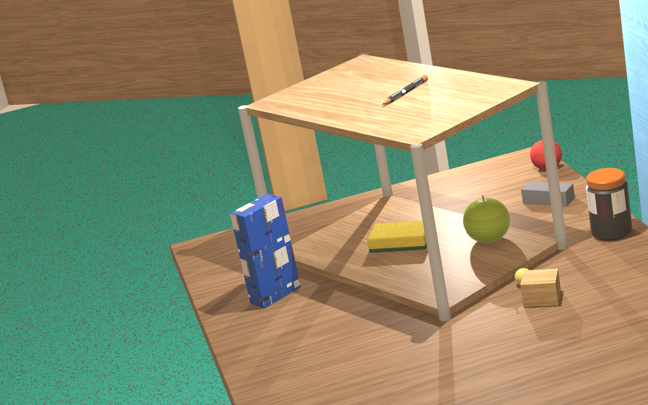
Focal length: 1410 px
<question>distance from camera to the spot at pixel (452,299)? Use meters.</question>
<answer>2.3 metres, roughly.</answer>
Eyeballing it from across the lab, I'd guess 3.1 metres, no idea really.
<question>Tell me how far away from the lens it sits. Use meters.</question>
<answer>Its depth is about 2.3 metres.</answer>
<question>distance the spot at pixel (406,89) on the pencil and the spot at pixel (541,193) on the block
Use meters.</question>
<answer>Straight line: 0.38 metres.</answer>
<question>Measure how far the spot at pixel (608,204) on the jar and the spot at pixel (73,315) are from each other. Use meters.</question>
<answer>2.57 metres or so.</answer>
